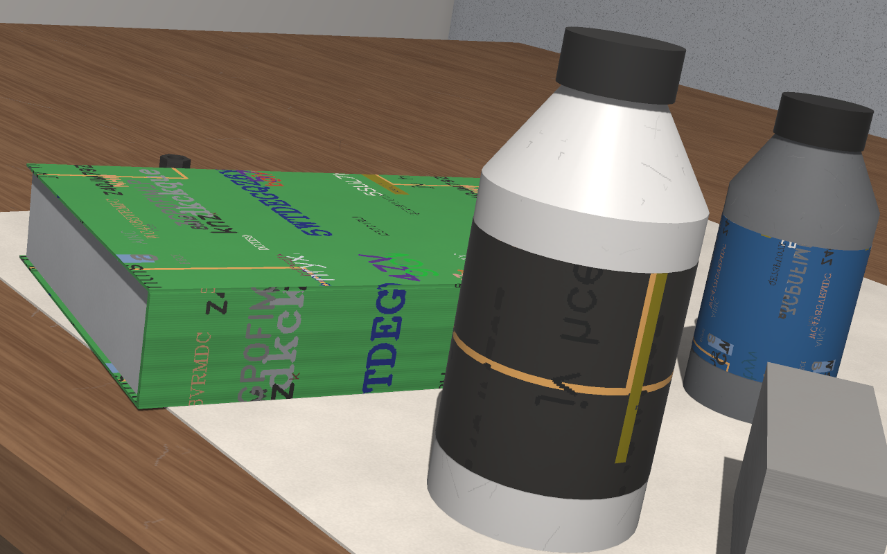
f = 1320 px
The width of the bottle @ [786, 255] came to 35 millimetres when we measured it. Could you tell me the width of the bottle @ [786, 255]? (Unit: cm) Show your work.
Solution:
Real span = 3.5 cm (from the question)
So the width is 3.5 cm.
